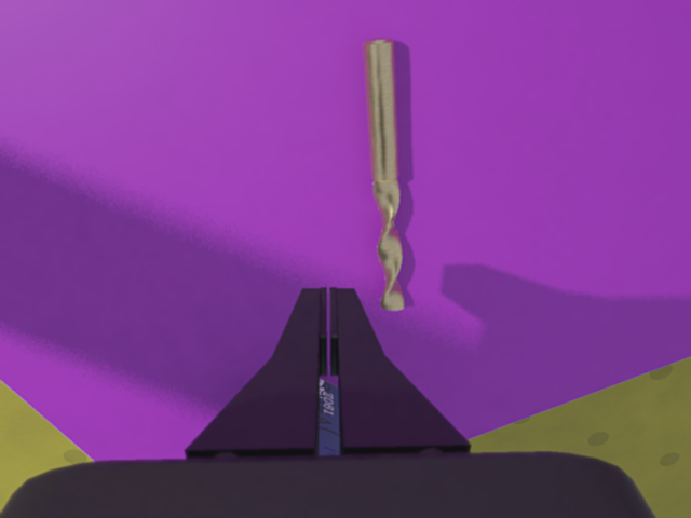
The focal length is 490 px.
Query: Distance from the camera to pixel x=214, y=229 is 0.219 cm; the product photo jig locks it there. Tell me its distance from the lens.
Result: That 0.219 cm doesn't fit this picture. I'd estimate 0.219m.
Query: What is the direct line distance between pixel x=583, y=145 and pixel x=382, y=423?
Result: 0.171m
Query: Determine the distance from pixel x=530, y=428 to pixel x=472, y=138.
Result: 0.188m
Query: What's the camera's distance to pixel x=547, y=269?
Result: 0.24m
